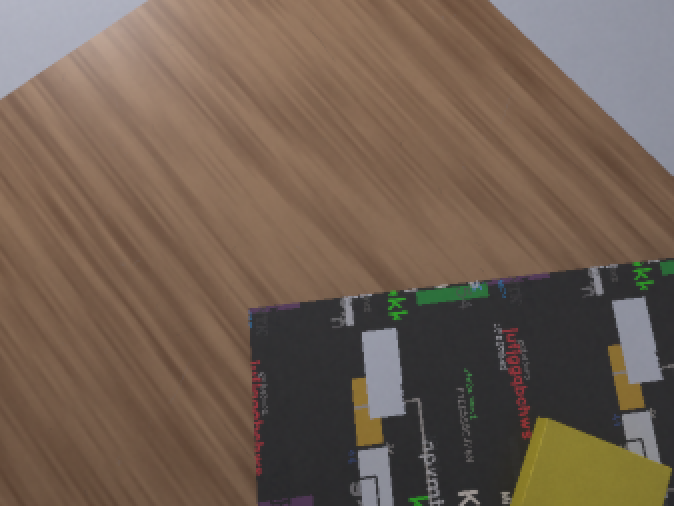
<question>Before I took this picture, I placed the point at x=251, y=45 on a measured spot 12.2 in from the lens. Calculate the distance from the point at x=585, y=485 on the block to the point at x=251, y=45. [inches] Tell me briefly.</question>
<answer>9.1 in</answer>
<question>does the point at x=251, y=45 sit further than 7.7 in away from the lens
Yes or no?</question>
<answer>Yes</answer>
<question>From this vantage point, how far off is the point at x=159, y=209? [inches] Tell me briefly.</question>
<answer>The depth is 11.7 in.</answer>
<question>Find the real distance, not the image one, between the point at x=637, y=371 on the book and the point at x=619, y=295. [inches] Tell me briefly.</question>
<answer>Straight line: 1.2 in.</answer>
